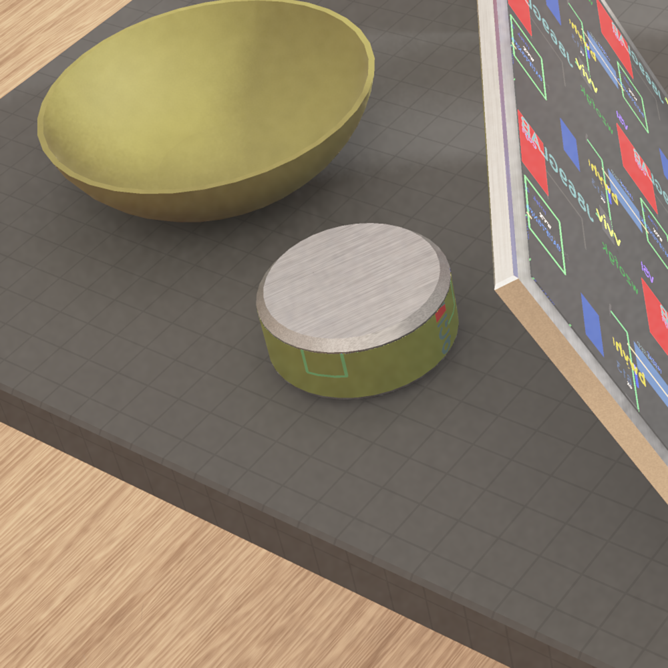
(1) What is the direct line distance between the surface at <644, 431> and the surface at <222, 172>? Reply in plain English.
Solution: It's about 388 mm.
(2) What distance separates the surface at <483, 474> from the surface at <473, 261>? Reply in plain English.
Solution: Approximately 136 mm.
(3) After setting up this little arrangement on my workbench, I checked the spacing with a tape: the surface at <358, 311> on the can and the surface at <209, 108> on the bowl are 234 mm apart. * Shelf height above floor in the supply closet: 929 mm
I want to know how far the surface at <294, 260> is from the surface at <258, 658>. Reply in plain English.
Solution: It comes to 943 mm.
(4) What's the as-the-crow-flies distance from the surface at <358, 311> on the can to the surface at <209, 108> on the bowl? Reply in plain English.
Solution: 234 mm, as you mentioned.
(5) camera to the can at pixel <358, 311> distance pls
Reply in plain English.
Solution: It's 735 mm away.
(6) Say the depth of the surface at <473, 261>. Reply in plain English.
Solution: 803 mm.
